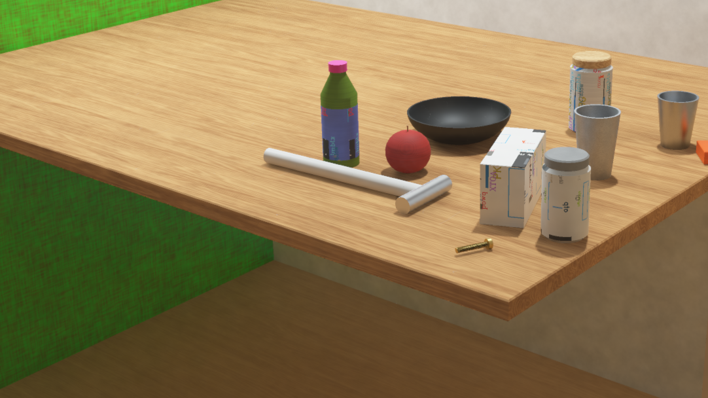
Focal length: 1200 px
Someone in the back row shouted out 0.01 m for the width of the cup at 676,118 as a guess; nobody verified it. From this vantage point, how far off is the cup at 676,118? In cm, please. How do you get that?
Physical size ~ 5.7 cm
Edges: (659, 120), (694, 120)
Apparent size = 694 - 659 = 35 px
Distance from the camera = focal length * physical size / apparent size = 1200 * 5.7 / 35 = 195.4 cm
